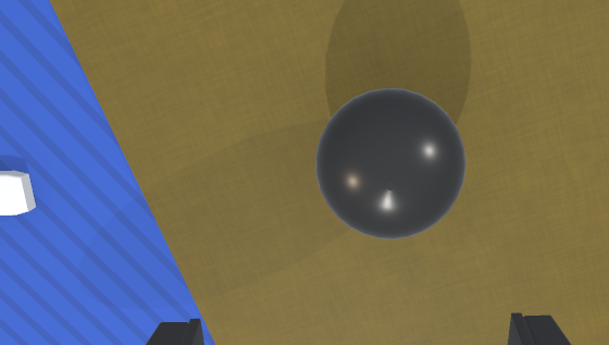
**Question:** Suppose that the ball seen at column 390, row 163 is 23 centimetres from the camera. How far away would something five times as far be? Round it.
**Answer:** 115 centimetres

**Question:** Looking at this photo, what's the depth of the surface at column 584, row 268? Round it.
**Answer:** roughly 29 centimetres

